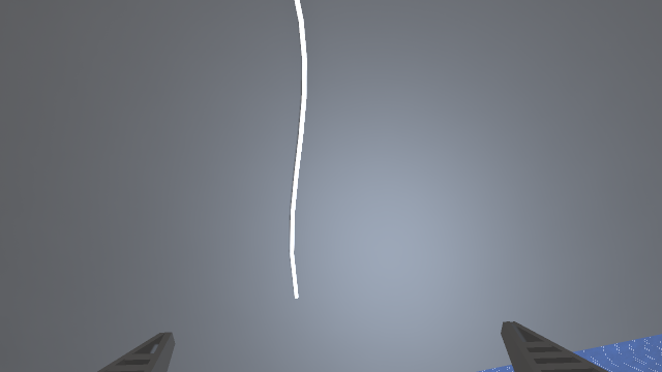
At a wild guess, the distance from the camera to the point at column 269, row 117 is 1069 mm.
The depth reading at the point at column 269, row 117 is 354 mm.
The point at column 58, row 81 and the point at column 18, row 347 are 280 mm apart.
